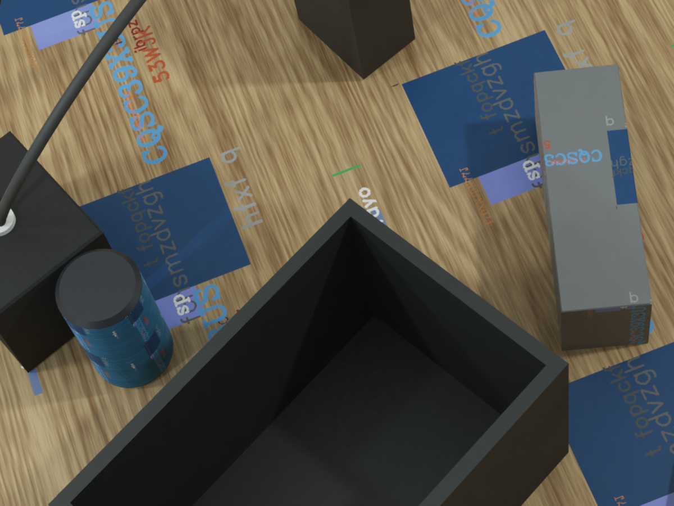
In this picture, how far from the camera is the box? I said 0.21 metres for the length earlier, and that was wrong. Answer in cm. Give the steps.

Physical size ≈ 22.2 cm
Opposite edges: (577, 68), (608, 346)
Apparent size = √((608 − 577)² + (346 − 68)²) = 280 px
Focal length ≈ 1720 px
Depth = focal length × physical size / apparent size = 1720 × 22.2 / 280 = 136.4 cm
